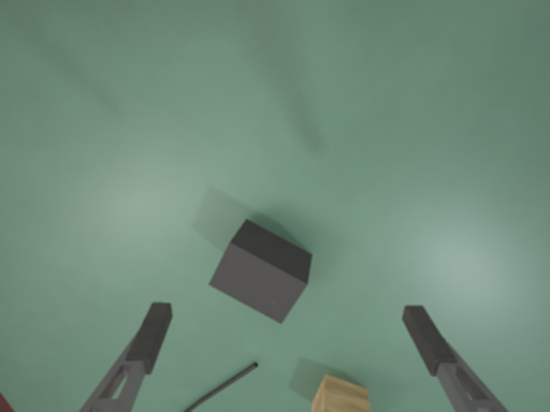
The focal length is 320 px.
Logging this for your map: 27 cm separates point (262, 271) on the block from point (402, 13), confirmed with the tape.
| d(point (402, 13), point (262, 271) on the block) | 27 cm. |
